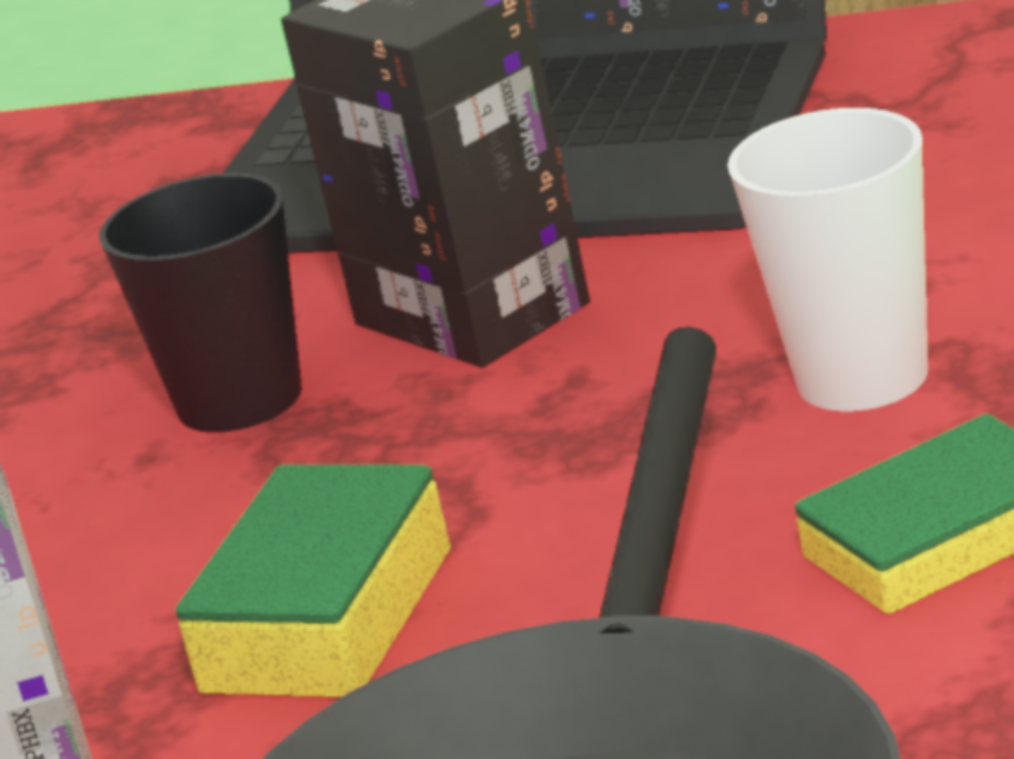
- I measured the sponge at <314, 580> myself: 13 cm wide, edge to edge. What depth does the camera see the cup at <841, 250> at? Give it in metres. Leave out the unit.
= 1.82
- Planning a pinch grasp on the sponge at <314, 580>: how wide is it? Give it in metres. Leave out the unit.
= 0.13
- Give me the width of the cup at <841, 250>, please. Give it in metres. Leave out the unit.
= 0.09
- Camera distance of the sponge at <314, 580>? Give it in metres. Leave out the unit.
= 1.72
